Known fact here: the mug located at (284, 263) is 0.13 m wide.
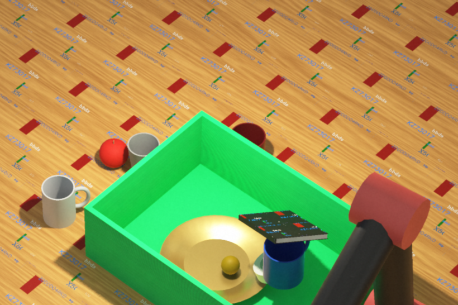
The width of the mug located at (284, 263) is 0.13 m.
